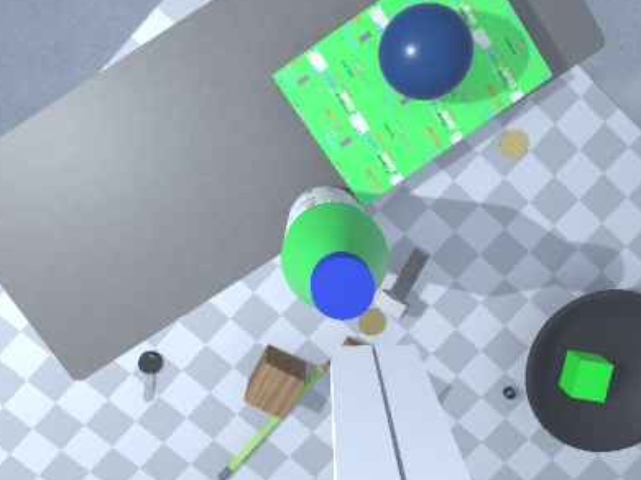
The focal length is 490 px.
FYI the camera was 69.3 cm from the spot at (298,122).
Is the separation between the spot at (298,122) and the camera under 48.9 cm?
Nope

